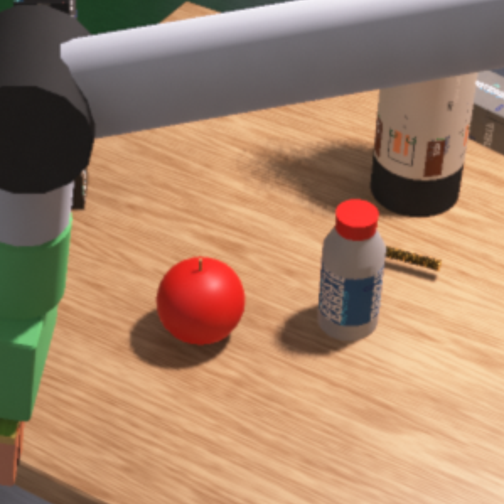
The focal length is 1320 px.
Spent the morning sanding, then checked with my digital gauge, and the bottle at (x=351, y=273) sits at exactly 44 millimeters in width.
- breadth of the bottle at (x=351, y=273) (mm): 44
